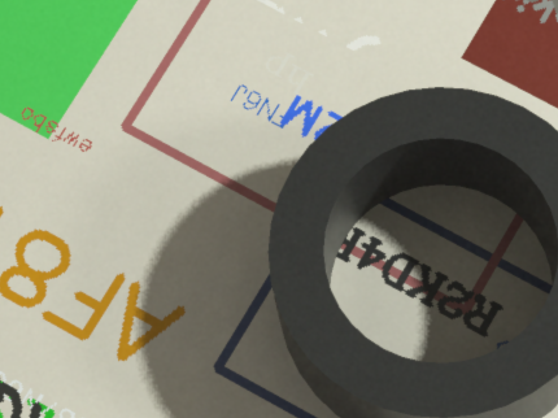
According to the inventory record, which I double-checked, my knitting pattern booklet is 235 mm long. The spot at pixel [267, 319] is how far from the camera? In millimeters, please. ~891 mm.
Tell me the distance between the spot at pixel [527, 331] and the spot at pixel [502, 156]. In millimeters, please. ~60 mm.
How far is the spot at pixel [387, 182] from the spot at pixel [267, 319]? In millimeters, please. ~62 mm.
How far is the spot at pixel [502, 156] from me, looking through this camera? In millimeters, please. ~854 mm.
